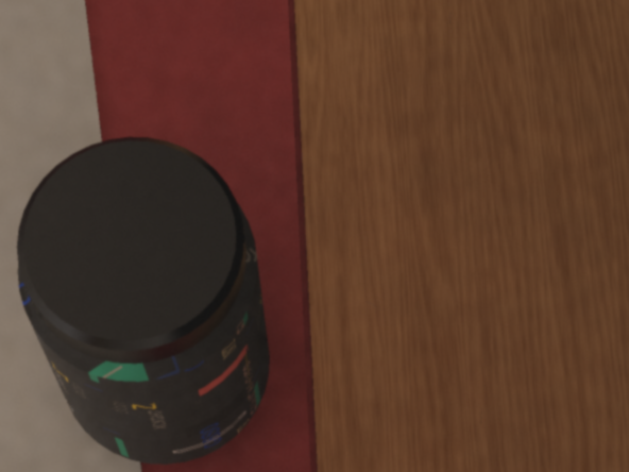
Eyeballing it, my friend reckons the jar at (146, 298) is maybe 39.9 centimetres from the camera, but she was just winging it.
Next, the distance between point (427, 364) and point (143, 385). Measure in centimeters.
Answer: 81.9 centimetres.
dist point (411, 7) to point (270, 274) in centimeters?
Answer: 81.8 centimetres.
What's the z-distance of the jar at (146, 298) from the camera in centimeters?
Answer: 52.4 centimetres.
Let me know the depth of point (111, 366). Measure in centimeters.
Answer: 53.6 centimetres.
